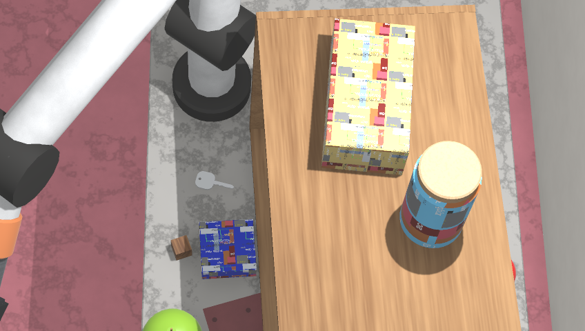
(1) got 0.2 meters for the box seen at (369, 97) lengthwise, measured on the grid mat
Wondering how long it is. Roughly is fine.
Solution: 0.2 meters
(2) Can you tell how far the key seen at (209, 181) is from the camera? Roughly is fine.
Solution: 2.2 meters
